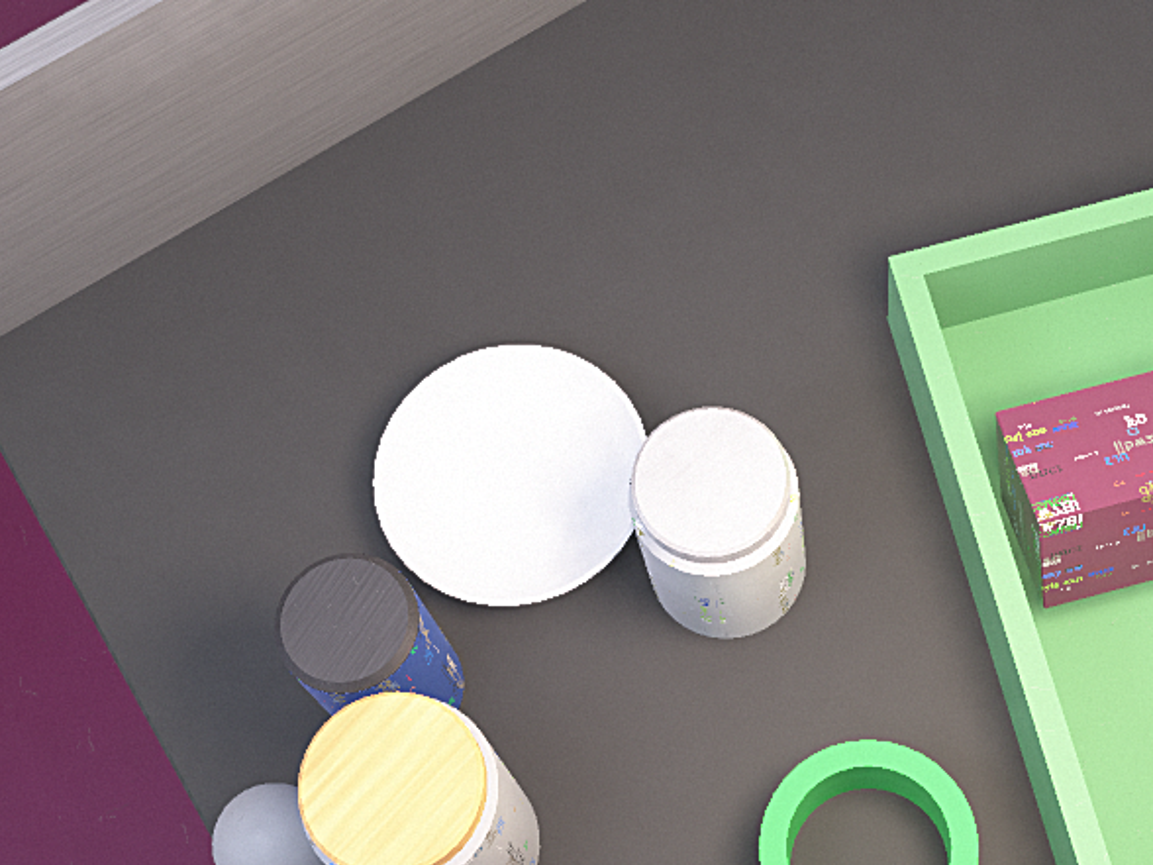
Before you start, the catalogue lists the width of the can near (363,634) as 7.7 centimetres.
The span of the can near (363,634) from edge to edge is 7.7 centimetres.
